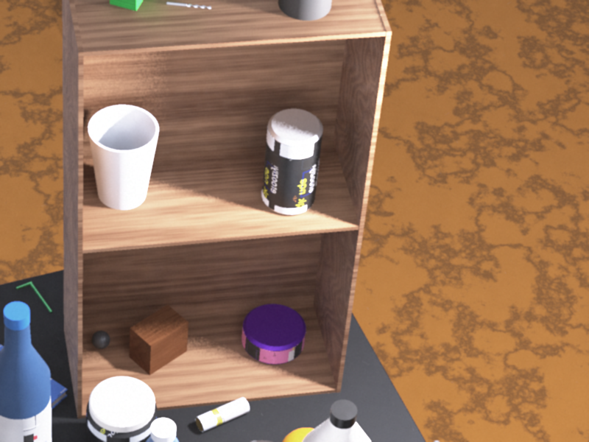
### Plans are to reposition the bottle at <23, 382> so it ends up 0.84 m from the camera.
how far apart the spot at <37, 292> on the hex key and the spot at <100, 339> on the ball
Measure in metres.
My estimate is 0.14 m.

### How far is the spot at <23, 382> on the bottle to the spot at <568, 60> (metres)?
It's about 2.21 m.

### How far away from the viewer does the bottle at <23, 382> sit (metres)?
Somewhere near 2.4 m.

